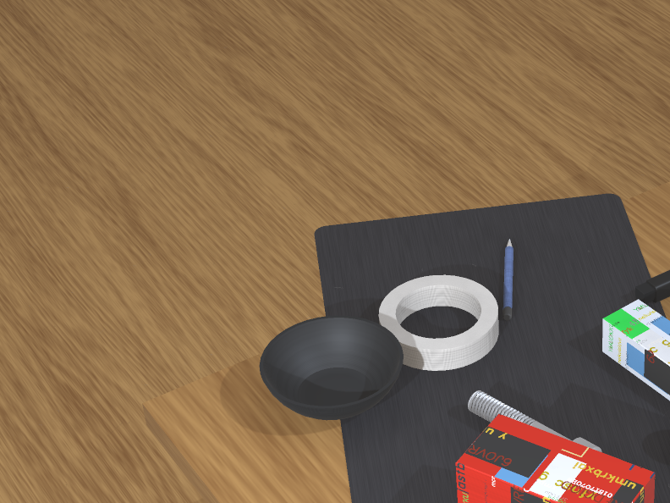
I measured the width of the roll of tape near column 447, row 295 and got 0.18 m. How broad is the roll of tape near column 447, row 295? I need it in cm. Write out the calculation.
Real span = 18.0 cm (given)
Answer: 18.0 cm
